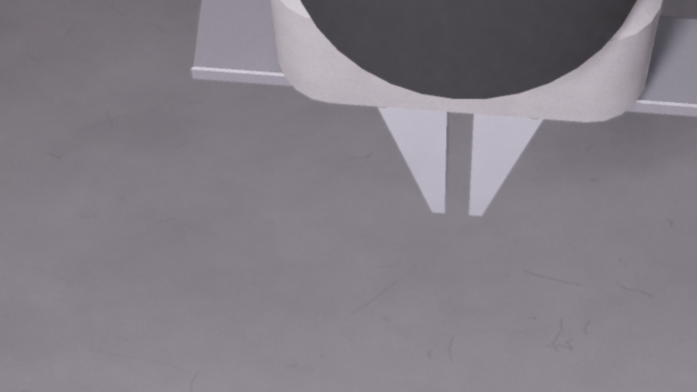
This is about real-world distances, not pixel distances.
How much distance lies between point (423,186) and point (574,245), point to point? They're about 0.263 m apart.
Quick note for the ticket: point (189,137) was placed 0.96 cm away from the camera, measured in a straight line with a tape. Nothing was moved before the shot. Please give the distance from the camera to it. I think there's been a mix-up: it looks like 0.963 m, not 0.96 cm.
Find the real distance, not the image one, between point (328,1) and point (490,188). Approximately 0.15 m.
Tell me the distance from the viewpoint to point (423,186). Roughly 0.621 m from the viewpoint.
